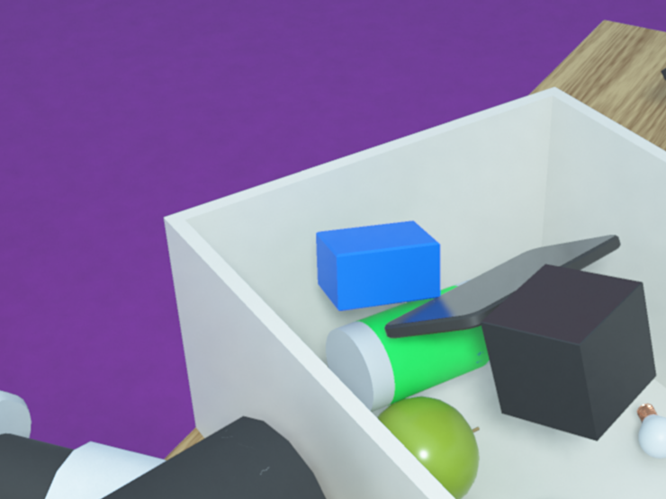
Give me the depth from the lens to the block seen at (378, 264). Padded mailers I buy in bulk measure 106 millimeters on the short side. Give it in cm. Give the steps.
Real size ≈ 7.6 cm
Edges: (316, 272), (440, 258)
Size in pixels = √((440 − 316)² + (272 − 258)²) = 125 px
Focal length ≈ 1200 px
Distance = focal length × real size ÷ size in pixels = 1200 × 7.6 ÷ 125 = 73.0 cm
